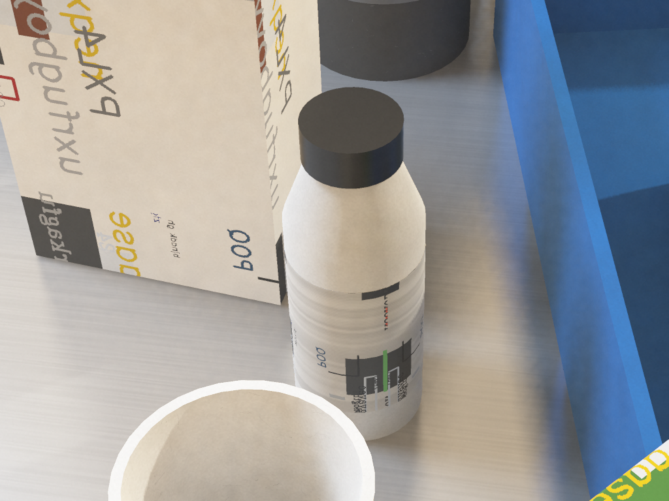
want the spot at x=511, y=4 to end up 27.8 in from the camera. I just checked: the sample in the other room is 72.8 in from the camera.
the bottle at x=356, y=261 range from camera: 15.4 in
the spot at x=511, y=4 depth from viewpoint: 21.7 in
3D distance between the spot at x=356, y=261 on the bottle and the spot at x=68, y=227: 6 in
